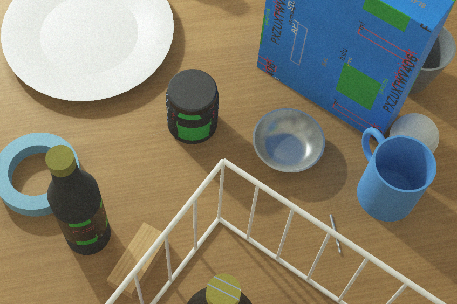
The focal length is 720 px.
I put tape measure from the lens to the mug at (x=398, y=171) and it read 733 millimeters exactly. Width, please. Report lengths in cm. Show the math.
Distance = 73.3 cm (from the question)
Opposite edges: (364, 171), (428, 186)
Size in pixels = sqrt((428 - 364)**2 + (186 - 171)**2) = 66 px
Actual size = distance * size in pixels / focal length = 73.3 * 66 / 720 = 6.7 cm
